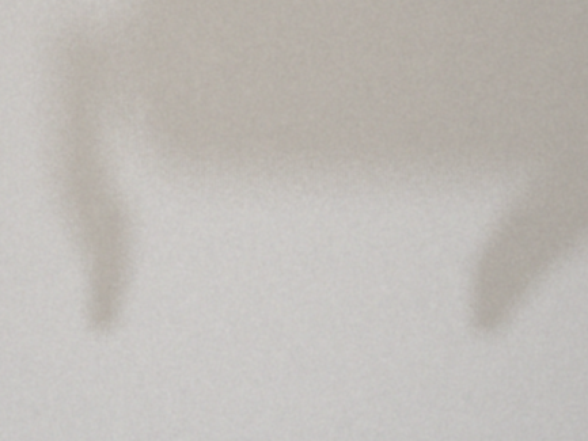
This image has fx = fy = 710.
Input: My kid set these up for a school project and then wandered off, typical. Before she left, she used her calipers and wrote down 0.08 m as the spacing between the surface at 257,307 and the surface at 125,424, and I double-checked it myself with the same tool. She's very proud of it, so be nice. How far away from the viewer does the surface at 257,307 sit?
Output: It's 0.32 m away.
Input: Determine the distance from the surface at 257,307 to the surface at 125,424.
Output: It's 0.08 m.
